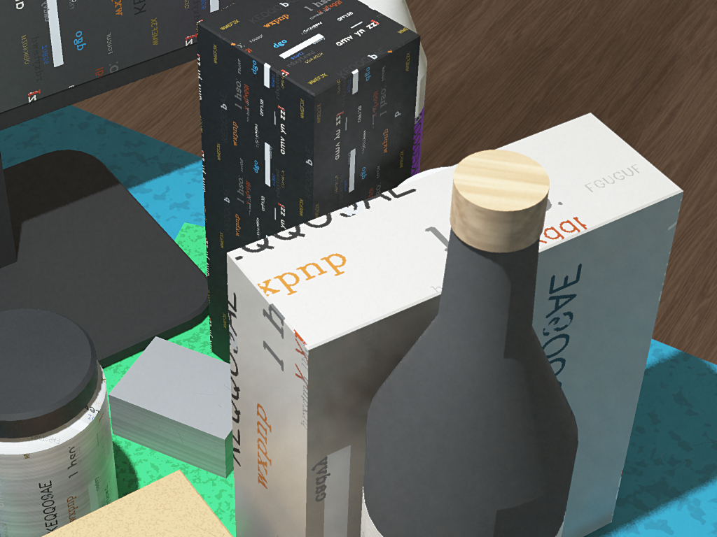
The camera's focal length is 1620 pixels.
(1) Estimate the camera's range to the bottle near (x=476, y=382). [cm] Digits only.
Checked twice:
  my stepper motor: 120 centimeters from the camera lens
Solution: 53.6
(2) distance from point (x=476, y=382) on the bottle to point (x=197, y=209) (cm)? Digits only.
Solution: 44
